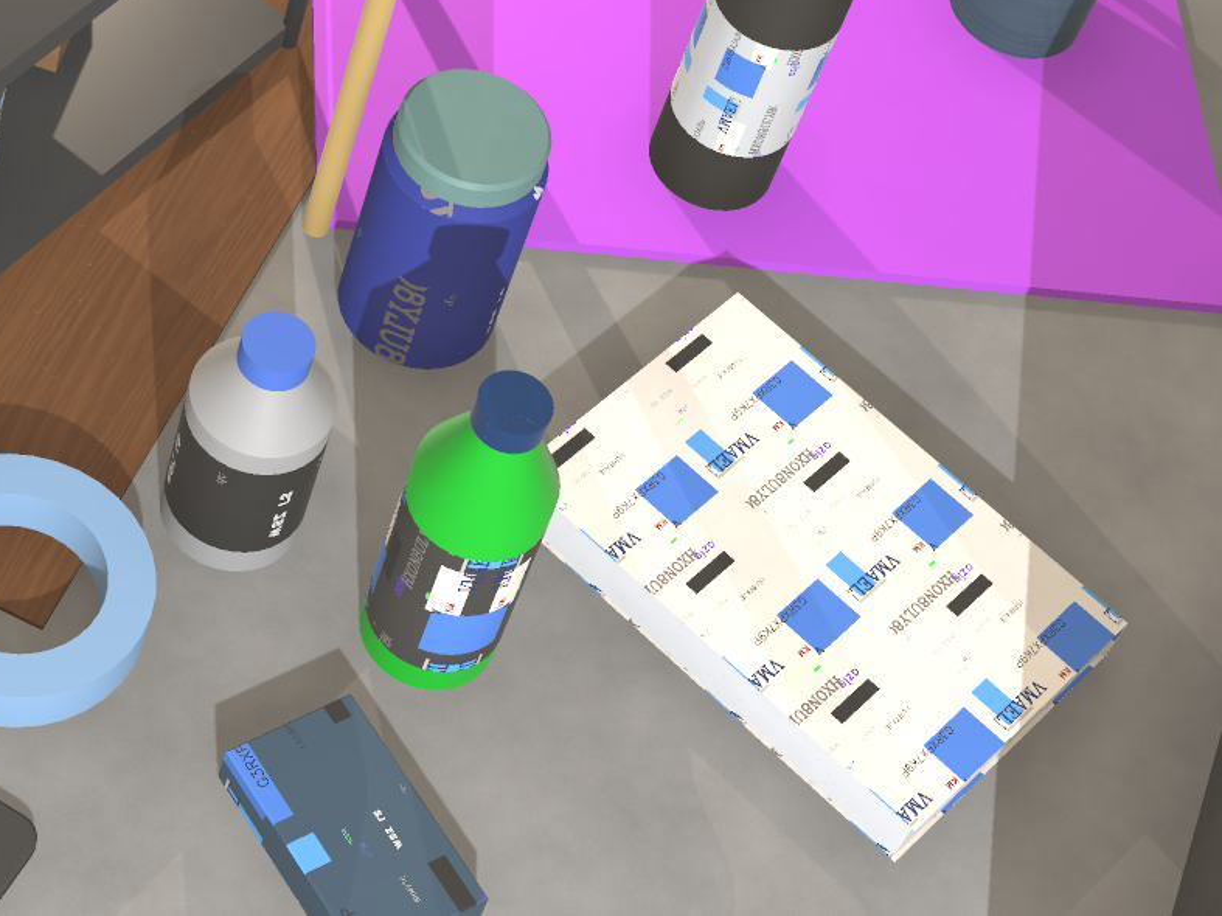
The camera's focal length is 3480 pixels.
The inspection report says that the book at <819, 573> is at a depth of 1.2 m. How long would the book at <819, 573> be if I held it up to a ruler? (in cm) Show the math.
Distance ≈ 120.0 cm (from the question)
Edge pixels: (619, 388), (1013, 744)
Size in the image = √((1013 - 619)² + (744 - 388)²) = 531 px
Actual size = distance × size in the image / focal length = 120.0 × 531 / 3480 = 18.3 cm
